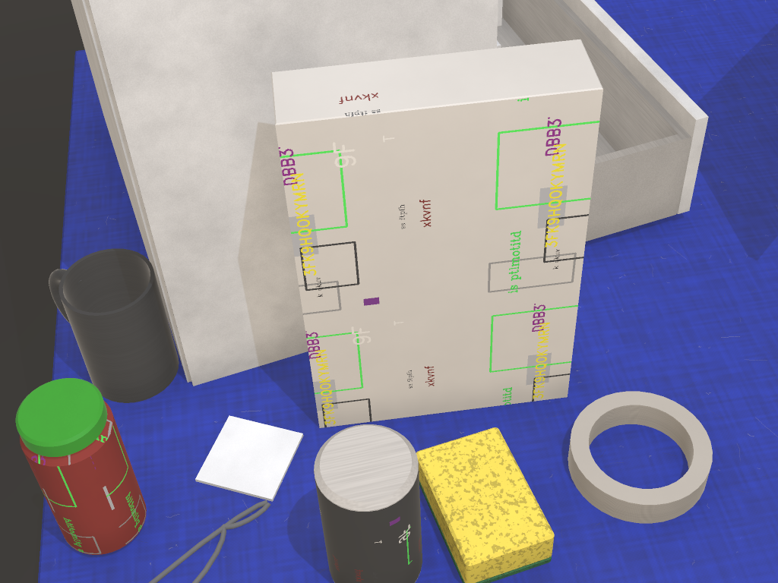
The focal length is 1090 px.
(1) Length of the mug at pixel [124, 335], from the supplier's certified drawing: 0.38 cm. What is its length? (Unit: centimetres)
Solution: Roughly 12.5 cm. The 0.38 cm figure must have the wrong number or unit.
